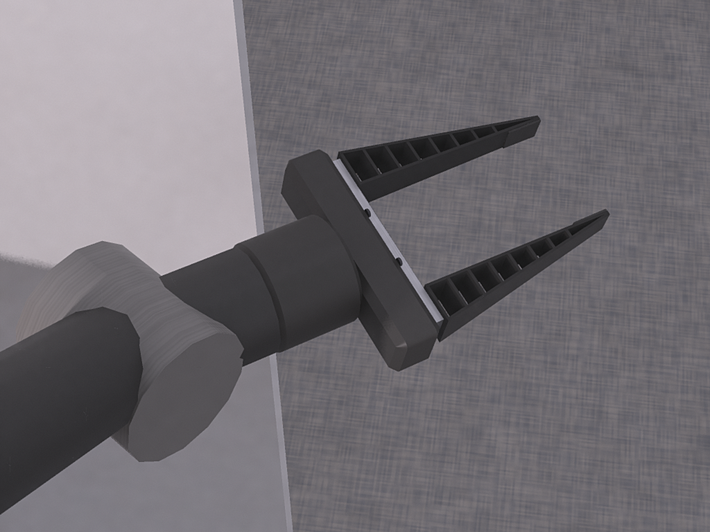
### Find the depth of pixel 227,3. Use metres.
0.783

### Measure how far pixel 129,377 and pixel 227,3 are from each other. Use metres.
0.233

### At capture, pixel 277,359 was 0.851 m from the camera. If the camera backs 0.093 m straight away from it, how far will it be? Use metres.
0.944

